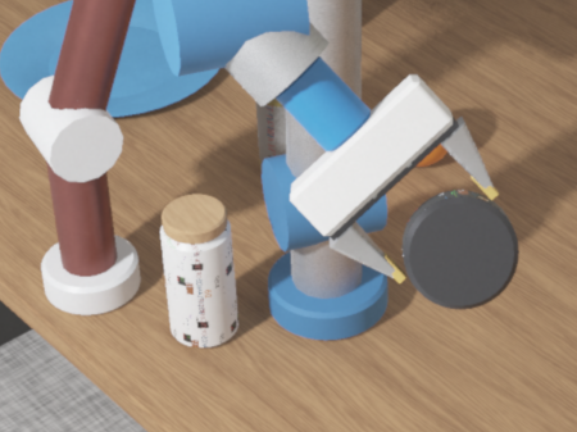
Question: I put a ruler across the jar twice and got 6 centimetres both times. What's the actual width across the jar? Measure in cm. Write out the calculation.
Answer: True span = 6.0 cm (your figure)
No estimate is needed, so the answer is 6.0 cm.
